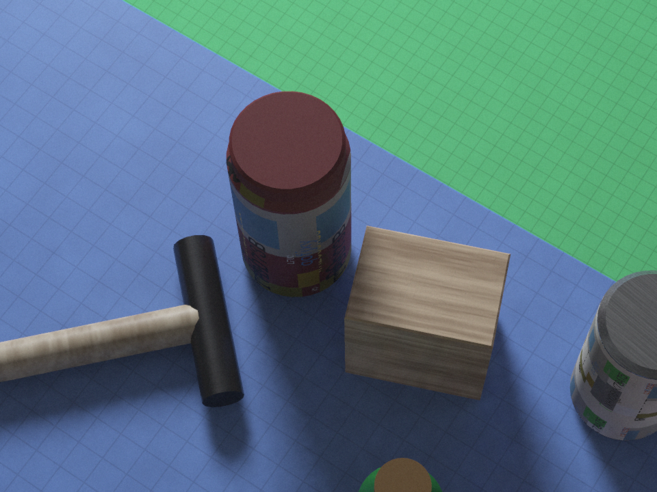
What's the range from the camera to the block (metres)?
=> approximately 0.837 m
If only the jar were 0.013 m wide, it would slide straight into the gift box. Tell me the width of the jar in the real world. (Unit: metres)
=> approximately 0.071 m
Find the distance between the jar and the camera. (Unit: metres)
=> approximately 0.809 m
